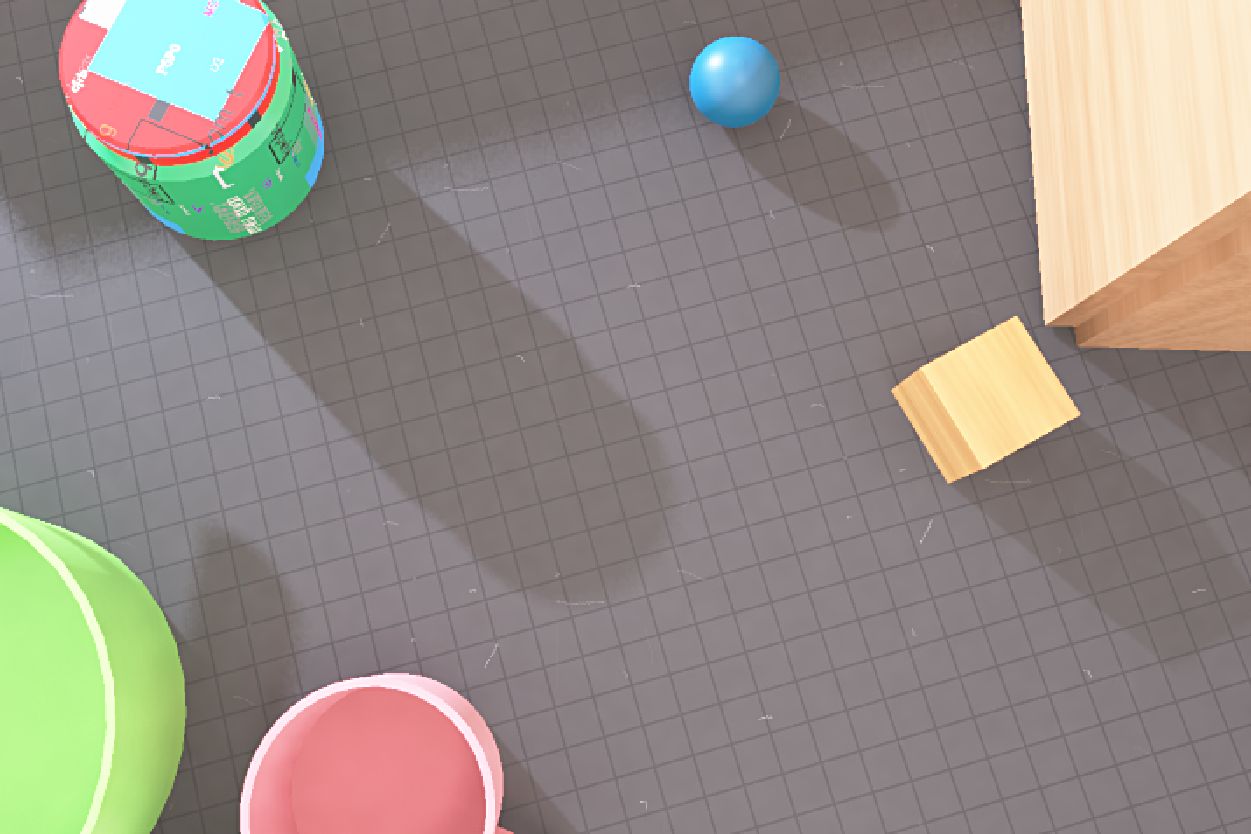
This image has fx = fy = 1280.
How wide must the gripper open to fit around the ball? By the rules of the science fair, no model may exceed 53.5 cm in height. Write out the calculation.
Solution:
Depth: about 55.5 cm
Edge pixels: (690, 82), (779, 82)
Apparent span = 779 - 690 = 89 px
Real span = depth * apparent span / focal length = 55.5 * 89 / 1280 = 3.9 cm
